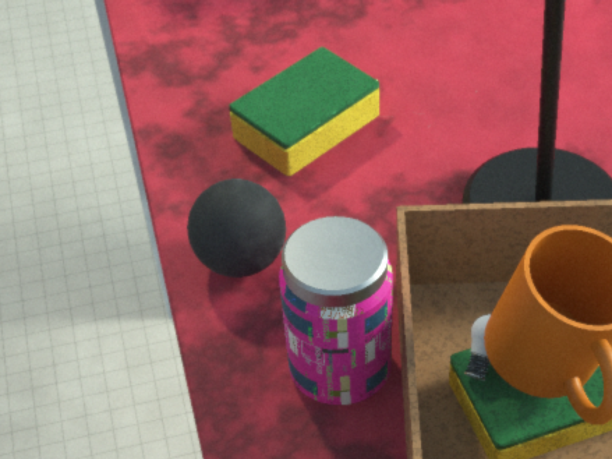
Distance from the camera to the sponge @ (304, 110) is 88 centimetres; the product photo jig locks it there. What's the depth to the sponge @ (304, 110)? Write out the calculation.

Distance = 88.0 cm (from the question)
There's nothing to calculate: the depth is 88.0 cm.
